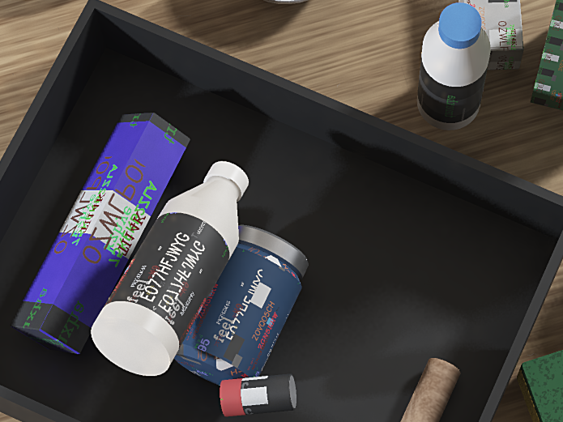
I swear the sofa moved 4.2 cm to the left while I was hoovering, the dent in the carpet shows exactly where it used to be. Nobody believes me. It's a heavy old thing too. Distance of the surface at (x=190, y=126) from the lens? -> about 143 cm
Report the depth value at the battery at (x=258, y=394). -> about 129 cm
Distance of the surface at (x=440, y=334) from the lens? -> about 137 cm
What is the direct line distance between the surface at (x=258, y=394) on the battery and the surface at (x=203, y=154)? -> about 22 cm
